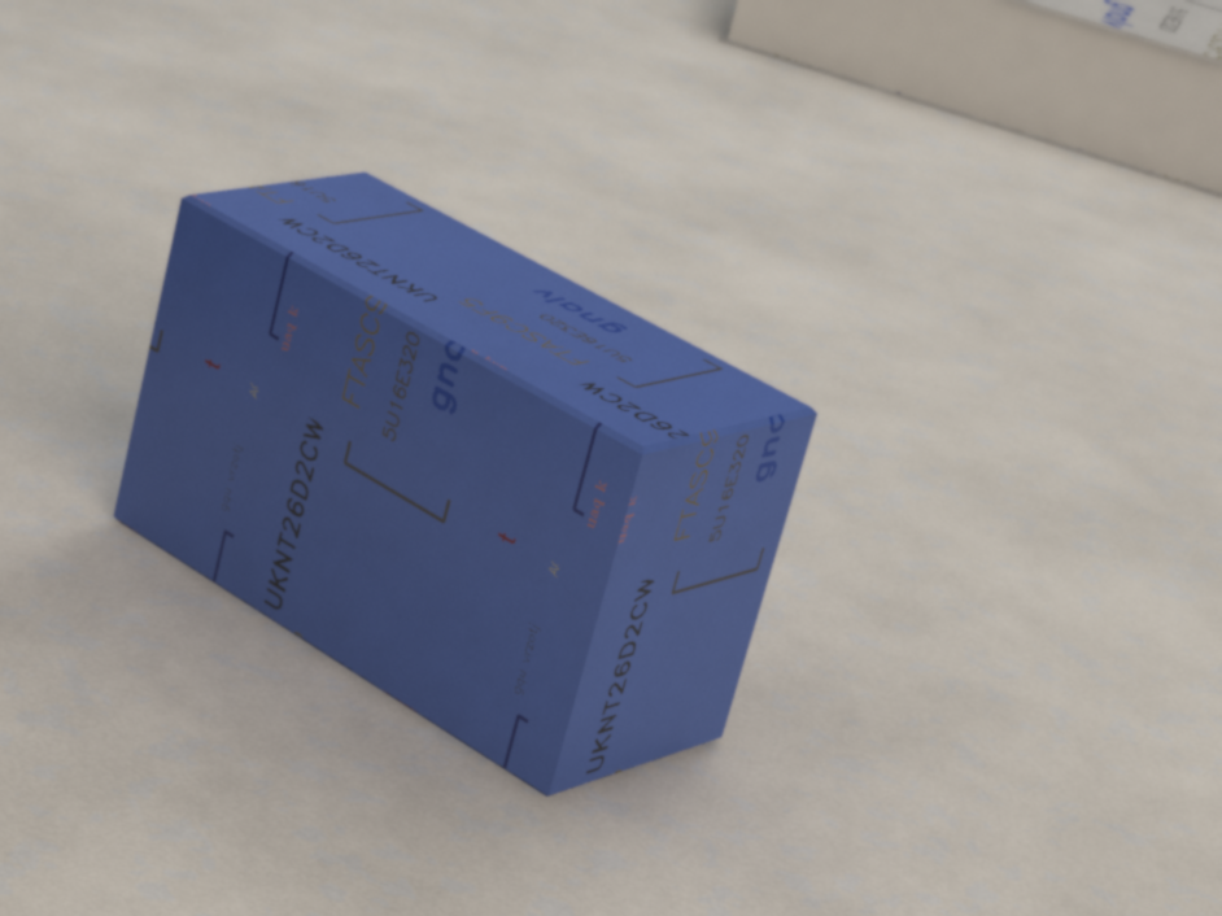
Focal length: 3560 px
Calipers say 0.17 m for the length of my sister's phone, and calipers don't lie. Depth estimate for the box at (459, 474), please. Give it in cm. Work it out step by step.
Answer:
Physical size: about 10.1 cm
Endpoints: (155, 325), (750, 639)
Size in the image = sqrt((750 - 155)^2 + (639 - 325)^2) = 673 px
Depth = focal length * physical size / size in the image = 3560 * 10.1 / 673 = 53.4 cm
